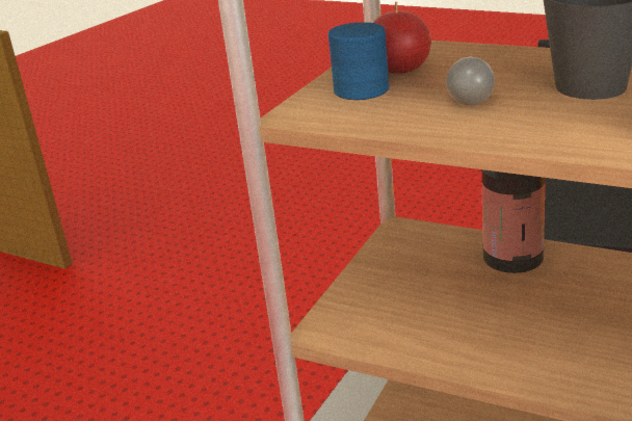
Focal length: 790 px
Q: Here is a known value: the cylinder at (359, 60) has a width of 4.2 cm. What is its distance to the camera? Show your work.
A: Real size ≈ 4.2 cm (your figure)
Opposite edges: (331, 63), (387, 58)
Size in pixels = √((387 - 331)² + (63 - 58)²) = 56 px
Depth = focal length × real size / size in pixels = 790 × 4.2 / 56 = 59.2 cm
